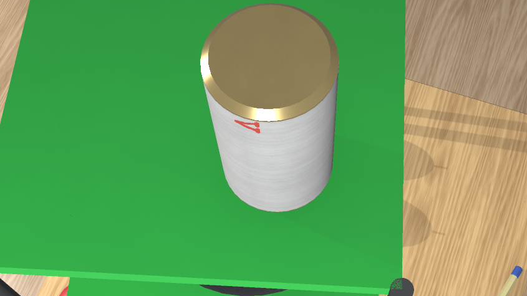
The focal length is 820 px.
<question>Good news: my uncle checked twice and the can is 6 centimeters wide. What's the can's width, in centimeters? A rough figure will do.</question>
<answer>6</answer>
